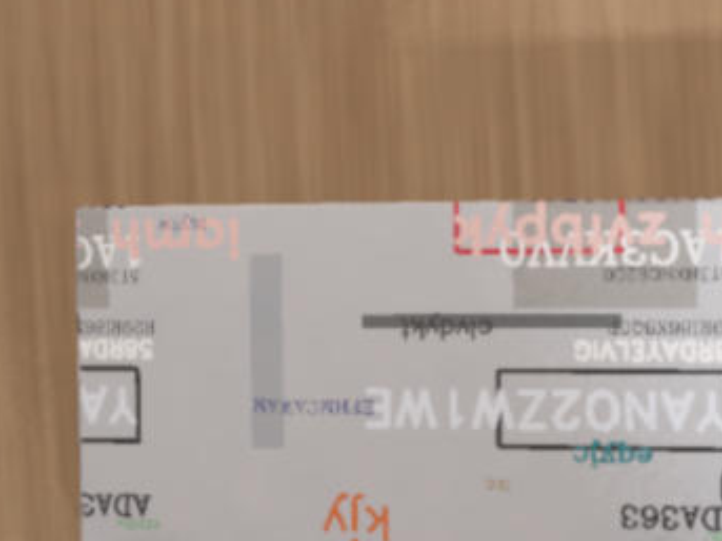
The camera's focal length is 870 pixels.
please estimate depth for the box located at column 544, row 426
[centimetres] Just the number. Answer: 14.7
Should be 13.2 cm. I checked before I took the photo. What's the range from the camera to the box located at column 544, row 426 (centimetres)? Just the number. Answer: 13.2
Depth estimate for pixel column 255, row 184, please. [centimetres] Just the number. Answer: 15.5
